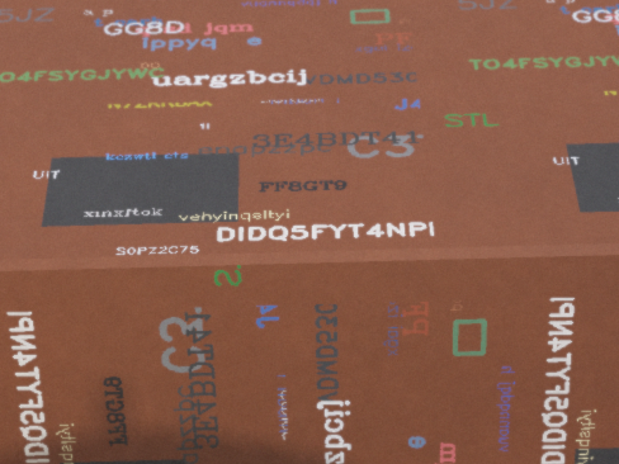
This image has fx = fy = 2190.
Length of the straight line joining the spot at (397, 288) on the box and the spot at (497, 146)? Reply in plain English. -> roughly 0.9 inches
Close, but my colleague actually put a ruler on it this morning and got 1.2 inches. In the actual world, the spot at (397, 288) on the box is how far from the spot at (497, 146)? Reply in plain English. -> 1.2 inches
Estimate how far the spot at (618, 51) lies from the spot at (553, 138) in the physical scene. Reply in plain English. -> It comes to 1.1 inches.
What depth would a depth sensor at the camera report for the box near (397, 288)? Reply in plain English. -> It's 11.3 inches away.
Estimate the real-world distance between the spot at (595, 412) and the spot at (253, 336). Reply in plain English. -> 1.9 inches
